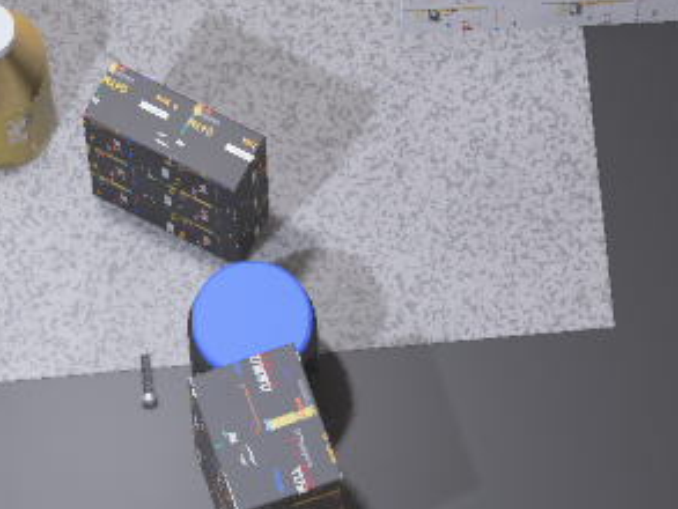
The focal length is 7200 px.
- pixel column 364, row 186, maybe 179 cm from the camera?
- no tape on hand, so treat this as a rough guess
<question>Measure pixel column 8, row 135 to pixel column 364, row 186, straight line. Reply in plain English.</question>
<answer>My estimate is 22 cm.</answer>
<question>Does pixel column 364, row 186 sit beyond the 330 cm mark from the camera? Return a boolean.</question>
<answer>True</answer>
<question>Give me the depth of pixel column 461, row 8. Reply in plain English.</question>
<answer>I'd estimate 426 cm.</answer>
